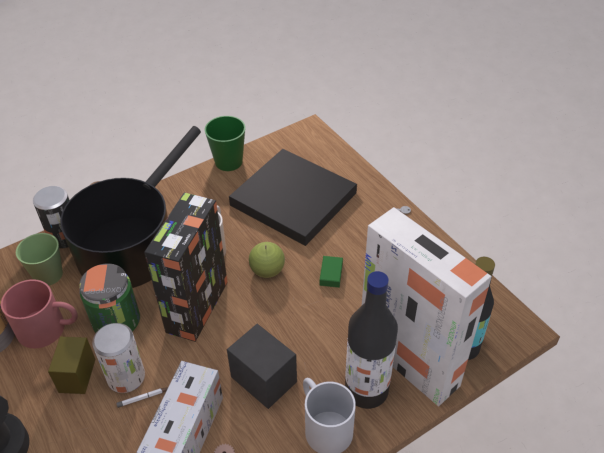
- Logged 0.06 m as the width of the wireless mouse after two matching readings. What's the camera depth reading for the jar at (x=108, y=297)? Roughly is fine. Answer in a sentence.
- The jar at (x=108, y=297) has a depth from the camera of 1.2 m.
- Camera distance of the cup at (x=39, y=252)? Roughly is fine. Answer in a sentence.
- The camera sees the cup at (x=39, y=252) at a depth of 1.4 m.
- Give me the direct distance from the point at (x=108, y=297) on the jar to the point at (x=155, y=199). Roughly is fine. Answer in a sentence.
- Between the point at (x=108, y=297) on the jar and the point at (x=155, y=199), the distance is 0.3 m.
